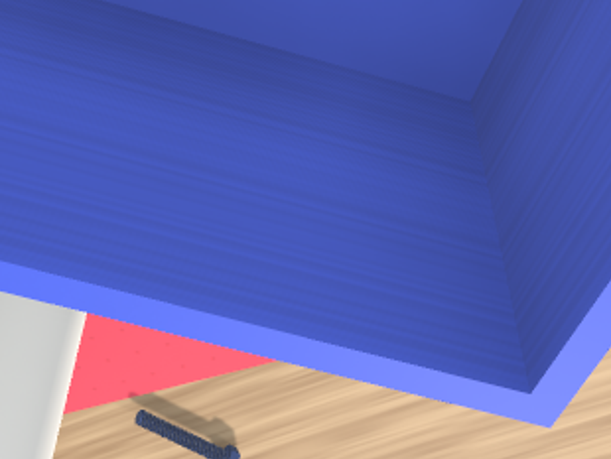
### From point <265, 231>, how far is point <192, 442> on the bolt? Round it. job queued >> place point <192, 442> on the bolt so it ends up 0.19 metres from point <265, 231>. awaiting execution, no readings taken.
0.16 metres.

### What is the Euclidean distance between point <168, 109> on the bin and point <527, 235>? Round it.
0.07 metres.

